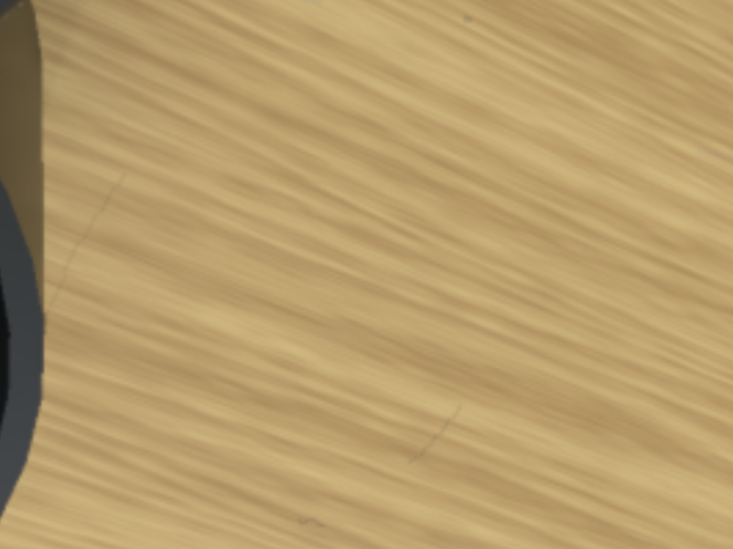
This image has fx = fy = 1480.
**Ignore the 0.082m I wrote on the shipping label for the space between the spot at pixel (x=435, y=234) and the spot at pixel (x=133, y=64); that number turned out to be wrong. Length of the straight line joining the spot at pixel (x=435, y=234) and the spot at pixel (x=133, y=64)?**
0.054m

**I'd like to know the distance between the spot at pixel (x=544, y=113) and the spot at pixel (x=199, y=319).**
0.061m

